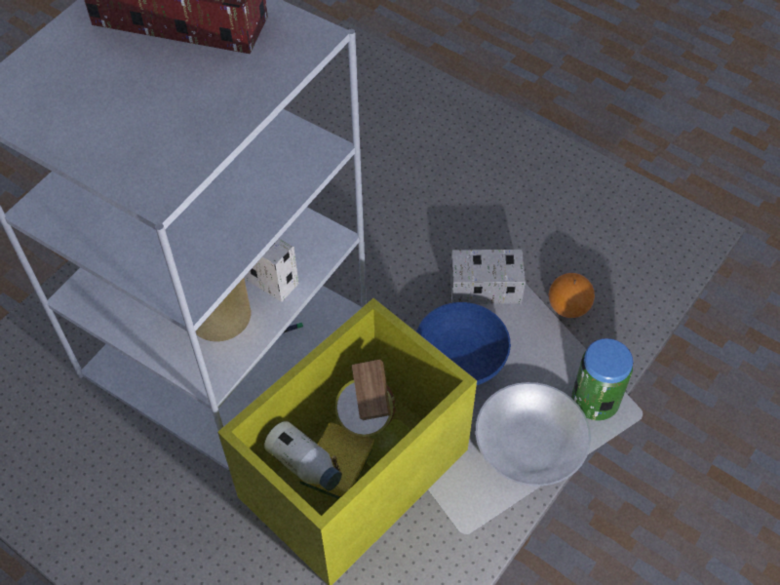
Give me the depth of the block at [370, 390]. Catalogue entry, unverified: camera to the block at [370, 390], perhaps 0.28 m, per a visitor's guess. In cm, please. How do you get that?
Real size ≈ 4.3 cm
Edge pixels: (356, 392), (386, 387)
Size in pixels = √((386 − 356)² + (392 − 387)²) = 30 px
Focal length ≈ 1050 px
Depth = focal length × real size ÷ size in pixels = 1050 × 4.3 ÷ 30 = 150.5 cm
